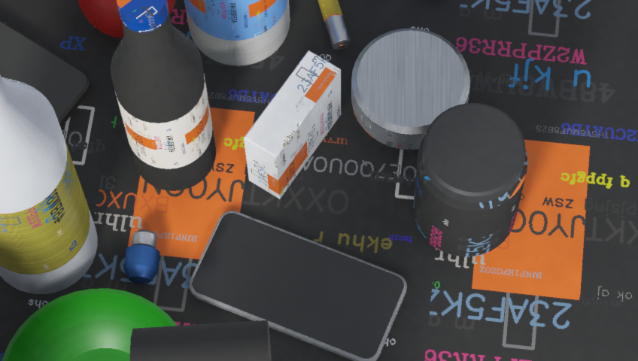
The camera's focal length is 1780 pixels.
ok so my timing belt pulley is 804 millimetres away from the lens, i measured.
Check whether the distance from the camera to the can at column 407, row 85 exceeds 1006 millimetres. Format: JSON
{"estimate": true}
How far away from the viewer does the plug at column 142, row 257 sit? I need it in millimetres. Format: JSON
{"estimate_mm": 1234}
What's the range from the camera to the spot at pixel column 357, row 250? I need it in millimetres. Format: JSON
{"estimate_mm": 1259}
